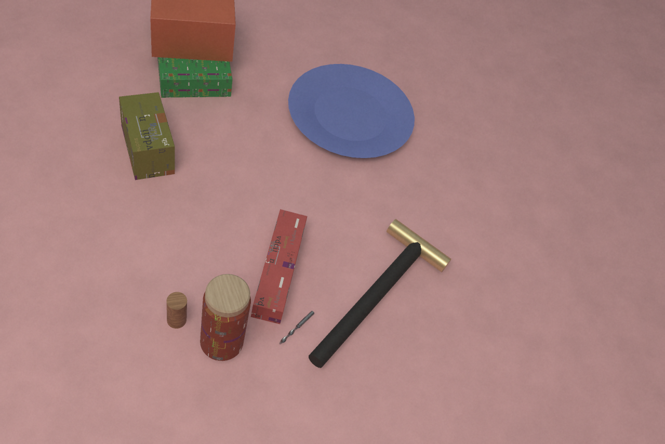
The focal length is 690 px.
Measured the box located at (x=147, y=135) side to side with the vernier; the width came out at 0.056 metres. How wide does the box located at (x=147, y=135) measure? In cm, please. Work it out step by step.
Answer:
True size ≈ 5.6 cm (your figure)
There's nothing to calculate: the width is 5.6 cm.
